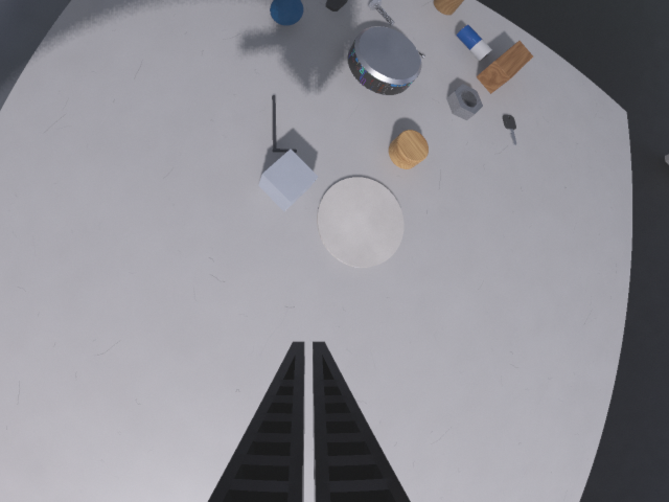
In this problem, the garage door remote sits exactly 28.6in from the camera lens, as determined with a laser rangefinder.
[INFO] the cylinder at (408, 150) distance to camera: 15.9in.
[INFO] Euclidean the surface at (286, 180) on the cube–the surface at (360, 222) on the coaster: 3.6in.
